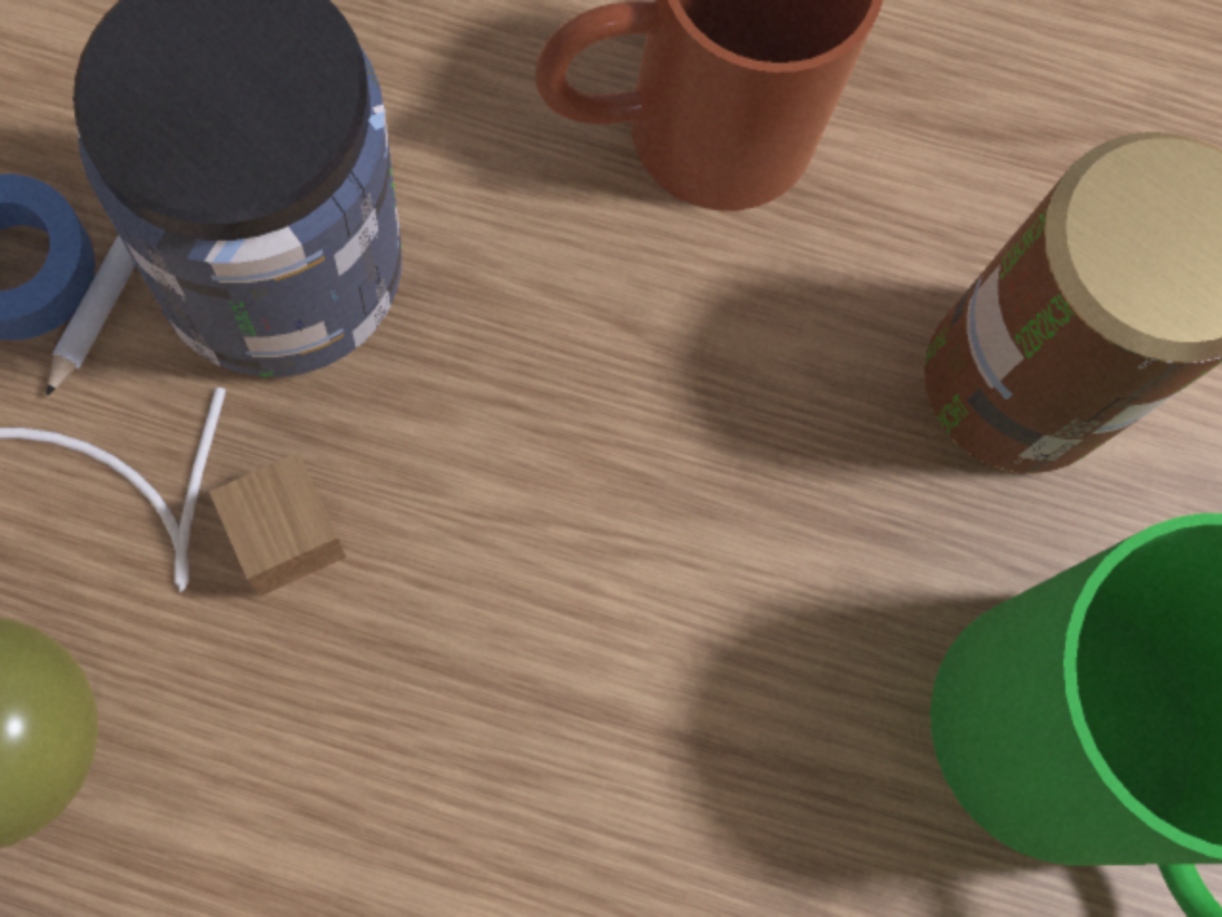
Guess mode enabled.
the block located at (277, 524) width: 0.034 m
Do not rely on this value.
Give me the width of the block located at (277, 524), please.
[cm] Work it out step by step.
Distance ≈ 46.5 cm
Endpoints: (234, 544), (321, 505)
Size in pixels = √((321 - 234)² + (544 - 505)²) = 95 px
Focal length ≈ 1500 px
Actual size = distance × size in pixels / focal length = 46.5 × 95 / 1500 = 2.9 cm
